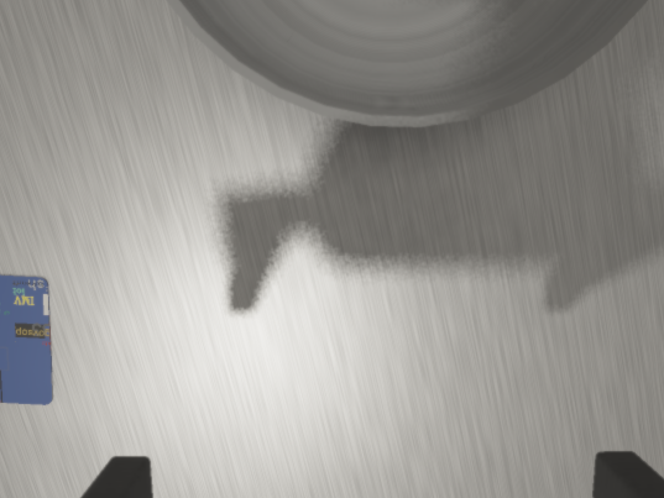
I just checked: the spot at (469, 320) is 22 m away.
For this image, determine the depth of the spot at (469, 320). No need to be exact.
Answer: That 22 m doesn't fit this picture. I'd estimate 0.19 m.
